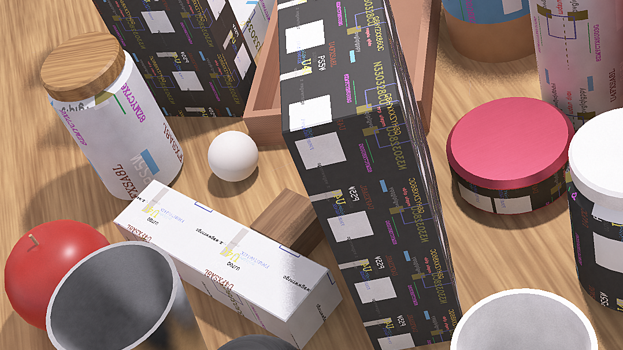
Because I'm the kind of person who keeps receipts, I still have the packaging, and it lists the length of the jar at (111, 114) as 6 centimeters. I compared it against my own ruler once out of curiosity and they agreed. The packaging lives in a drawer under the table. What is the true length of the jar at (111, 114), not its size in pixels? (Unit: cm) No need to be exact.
6 centimeters
